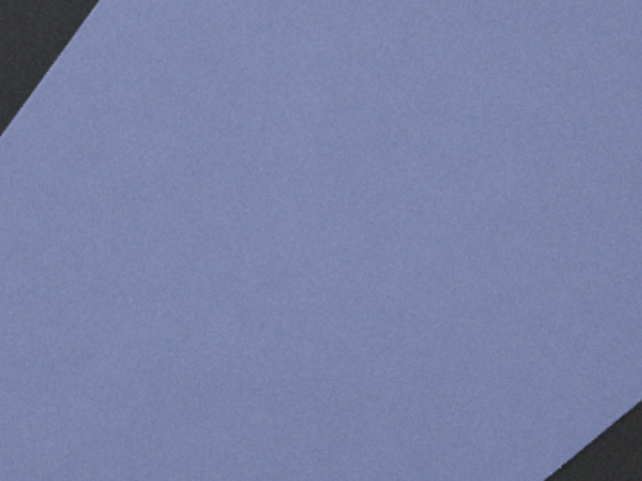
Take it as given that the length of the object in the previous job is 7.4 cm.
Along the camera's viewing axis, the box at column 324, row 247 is 13.9 cm out.
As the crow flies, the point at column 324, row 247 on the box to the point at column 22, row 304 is 5.6 cm.
